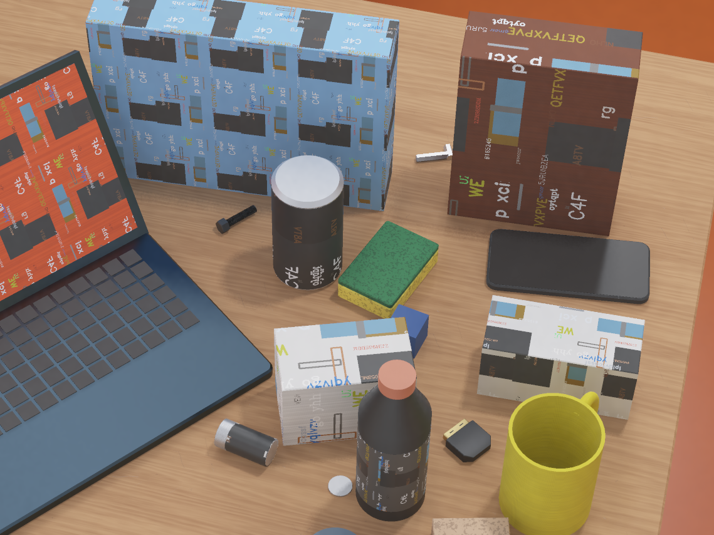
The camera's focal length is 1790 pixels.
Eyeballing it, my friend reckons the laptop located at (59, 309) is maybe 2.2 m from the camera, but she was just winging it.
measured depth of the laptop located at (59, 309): 1.66 m
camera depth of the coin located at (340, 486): 1.55 m
